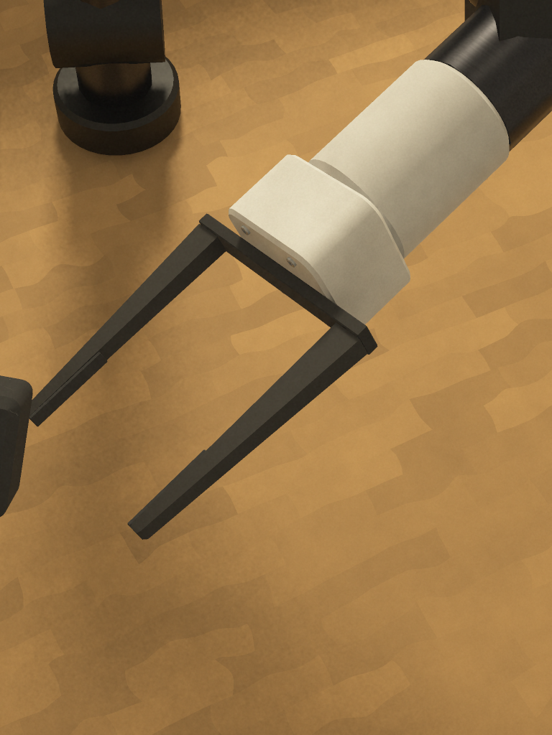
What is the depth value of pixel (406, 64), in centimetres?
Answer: 105.2 centimeters
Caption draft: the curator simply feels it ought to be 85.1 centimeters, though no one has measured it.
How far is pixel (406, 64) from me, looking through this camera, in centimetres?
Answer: 105.2 centimeters
